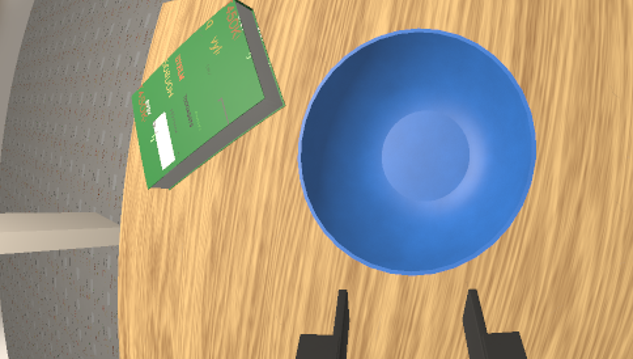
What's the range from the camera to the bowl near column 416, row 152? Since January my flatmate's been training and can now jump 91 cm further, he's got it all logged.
30.8 cm.
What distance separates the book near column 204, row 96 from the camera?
39.9 cm.
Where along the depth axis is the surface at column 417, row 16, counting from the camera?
31.8 cm.
